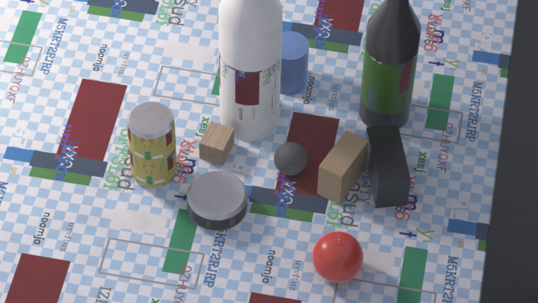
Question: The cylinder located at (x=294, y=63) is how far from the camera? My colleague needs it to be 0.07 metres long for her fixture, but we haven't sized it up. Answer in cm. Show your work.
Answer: True span ≈ 9.6 cm
Endpoints: (293, 94), (295, 31)
Span in the image = √((295 - 293)² + (94 - 31)²) = 63 px
Focal length ≈ 1560 px
Distance from the camera = focal length · true span / span in the image = 1560 · 9.6 / 63 = 237.7 cm
